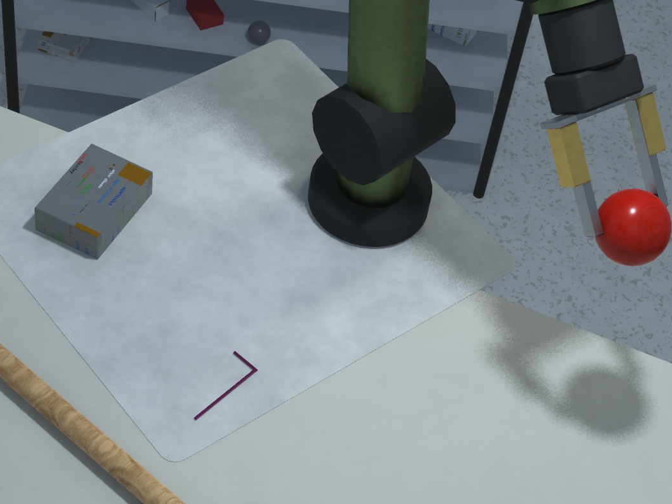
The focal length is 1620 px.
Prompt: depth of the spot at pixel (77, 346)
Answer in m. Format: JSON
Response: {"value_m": 1.61}

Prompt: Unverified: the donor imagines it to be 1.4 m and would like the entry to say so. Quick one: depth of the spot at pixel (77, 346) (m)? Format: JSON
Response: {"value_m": 1.61}

